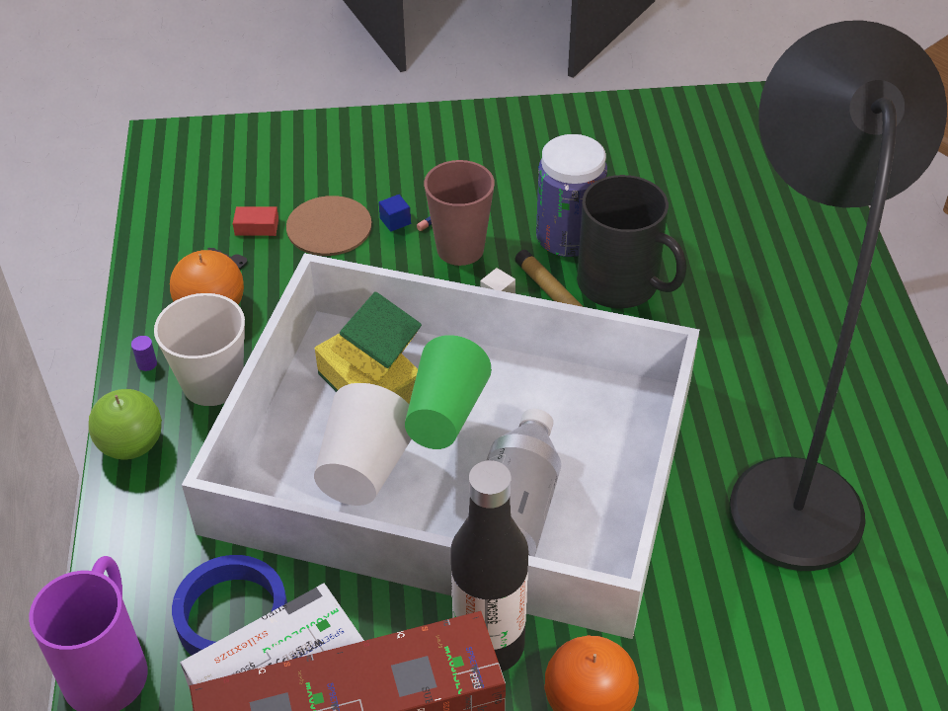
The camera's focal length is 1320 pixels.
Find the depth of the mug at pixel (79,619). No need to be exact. about 108 cm
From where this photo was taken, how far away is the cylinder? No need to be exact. about 131 cm
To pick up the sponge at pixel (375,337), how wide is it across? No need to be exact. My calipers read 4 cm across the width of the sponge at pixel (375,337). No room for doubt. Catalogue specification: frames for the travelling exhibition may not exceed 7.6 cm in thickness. 4 cm
